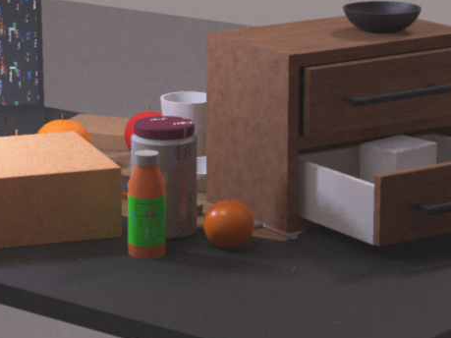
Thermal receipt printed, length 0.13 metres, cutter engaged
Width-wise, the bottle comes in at 0.04 metres.
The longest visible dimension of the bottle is 0.13 metres.
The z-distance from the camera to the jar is 2.45 metres.
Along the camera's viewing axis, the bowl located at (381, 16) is 2.56 metres out.
